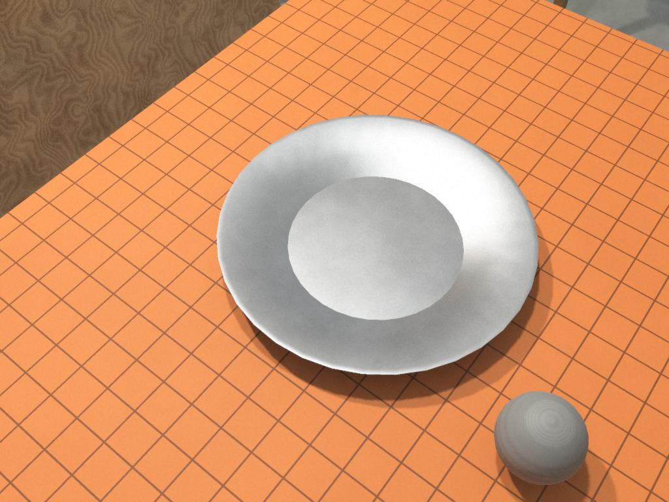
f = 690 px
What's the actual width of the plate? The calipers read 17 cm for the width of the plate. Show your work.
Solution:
Physical size ≈ 17.0 cm, as given
No estimate is needed, so the answer is 17.0 cm.
